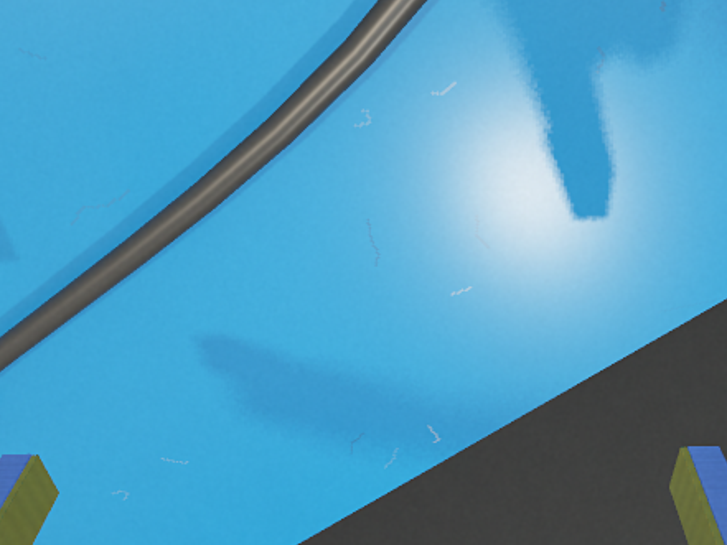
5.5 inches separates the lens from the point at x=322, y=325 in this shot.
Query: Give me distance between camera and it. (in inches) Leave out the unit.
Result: 5.5
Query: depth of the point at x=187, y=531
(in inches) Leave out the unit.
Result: 7.2
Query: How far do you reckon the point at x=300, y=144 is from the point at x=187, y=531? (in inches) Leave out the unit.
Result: 4.6
